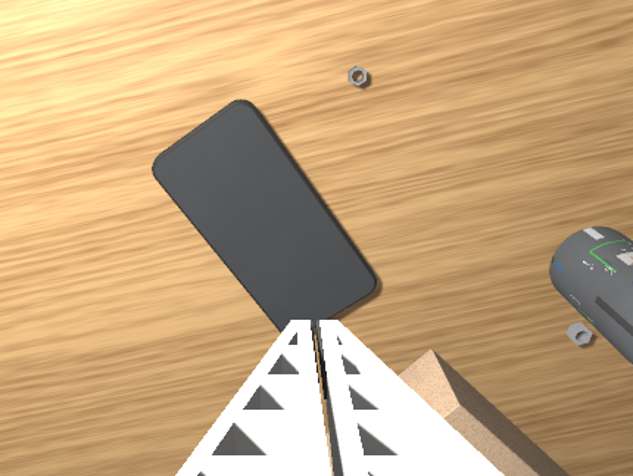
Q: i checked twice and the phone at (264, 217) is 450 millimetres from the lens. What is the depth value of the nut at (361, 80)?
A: It's 423 millimetres away.
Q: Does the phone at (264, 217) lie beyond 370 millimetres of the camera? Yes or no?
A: Yes.
